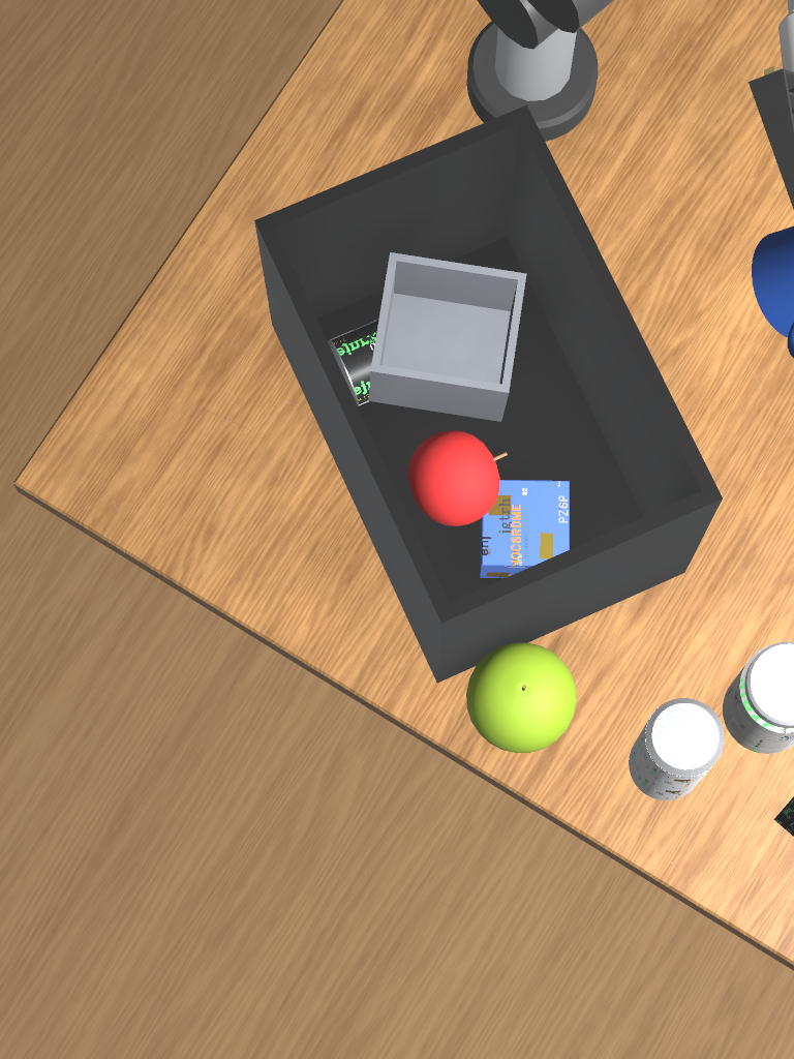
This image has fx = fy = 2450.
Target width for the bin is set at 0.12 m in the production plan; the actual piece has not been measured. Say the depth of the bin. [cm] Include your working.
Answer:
Actual size ≈ 9.7 cm
Edges: (377, 326), (515, 348)
Apparent size = √((515 - 377)² + (348 - 326)²) = 140 px
Depth = focal length · actual size / apparent size = 2450 · 9.7 / 140 = 169.8 cm
